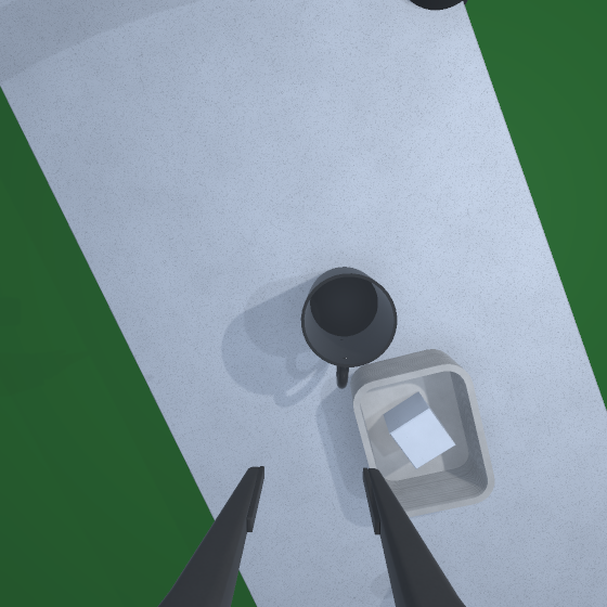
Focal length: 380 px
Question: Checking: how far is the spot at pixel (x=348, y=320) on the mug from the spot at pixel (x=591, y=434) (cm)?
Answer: 32.1

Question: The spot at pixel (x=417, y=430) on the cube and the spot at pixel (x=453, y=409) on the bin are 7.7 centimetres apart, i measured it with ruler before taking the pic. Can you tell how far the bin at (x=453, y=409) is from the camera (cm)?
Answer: 47.8

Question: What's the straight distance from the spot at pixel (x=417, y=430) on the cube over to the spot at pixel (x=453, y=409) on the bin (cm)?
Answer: 7.7

